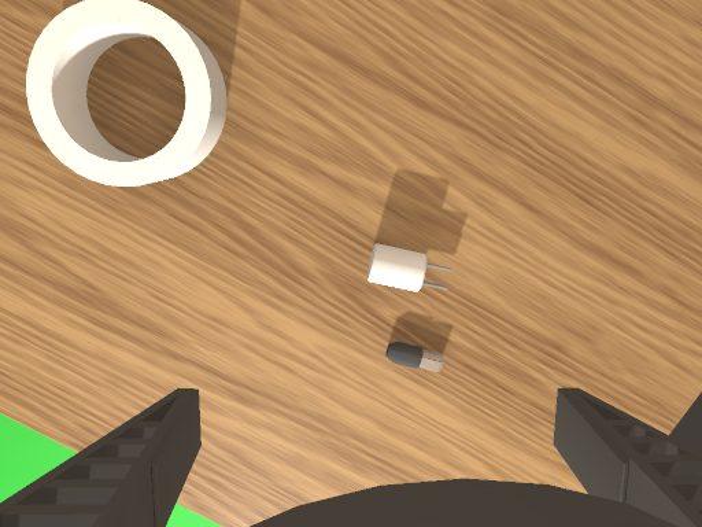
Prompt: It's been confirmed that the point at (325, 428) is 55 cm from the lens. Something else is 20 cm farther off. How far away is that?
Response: 75 cm.

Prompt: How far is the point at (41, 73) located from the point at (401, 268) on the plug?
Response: 29.5 cm.

